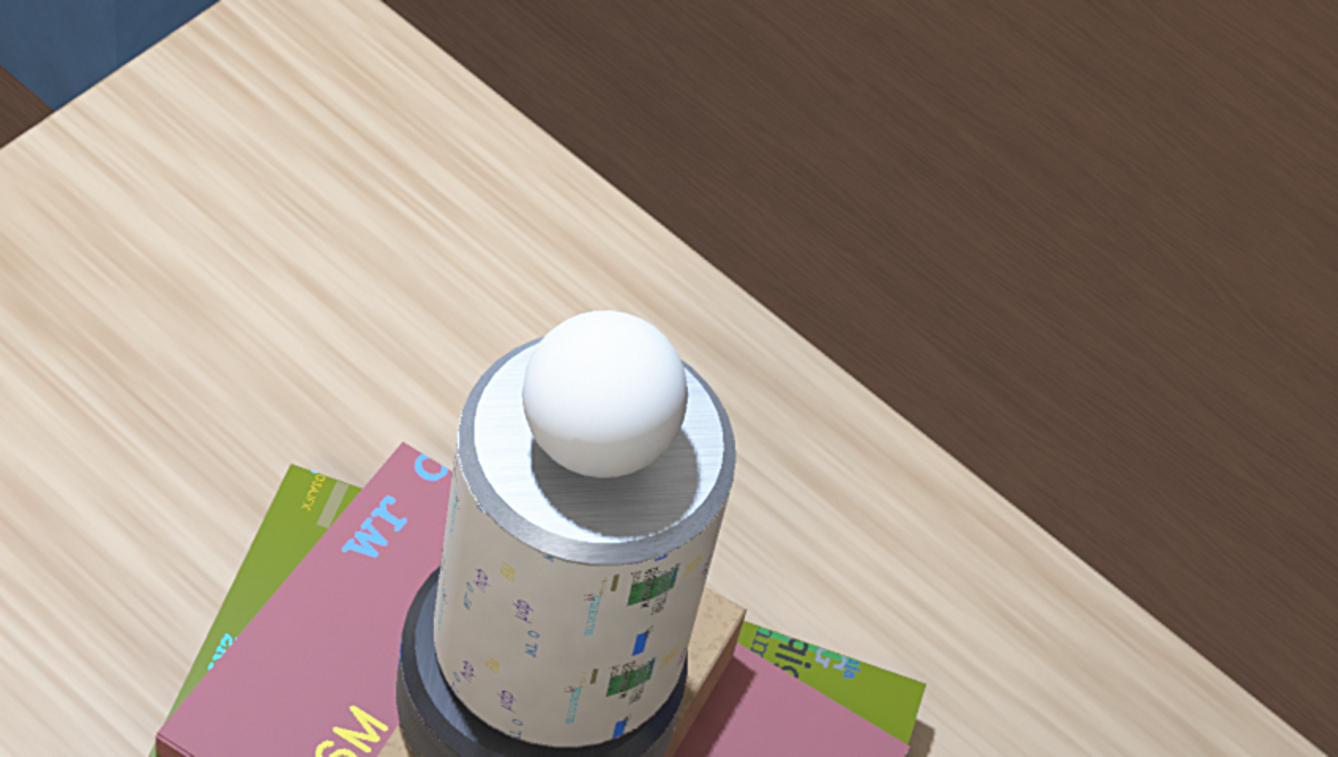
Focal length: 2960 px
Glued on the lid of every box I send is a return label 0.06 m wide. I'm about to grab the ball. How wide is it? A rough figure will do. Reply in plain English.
Maybe 0.04 m.

